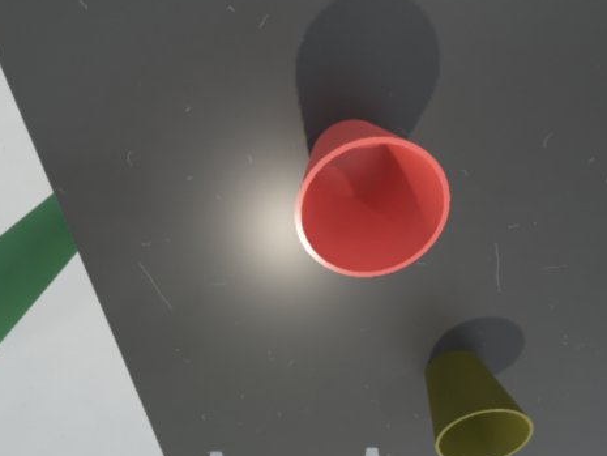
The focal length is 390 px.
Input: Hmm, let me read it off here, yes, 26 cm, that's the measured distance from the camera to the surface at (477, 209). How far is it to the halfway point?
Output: That would be 13 cm.
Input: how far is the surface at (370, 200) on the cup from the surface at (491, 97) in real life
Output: I get 8.9 cm.
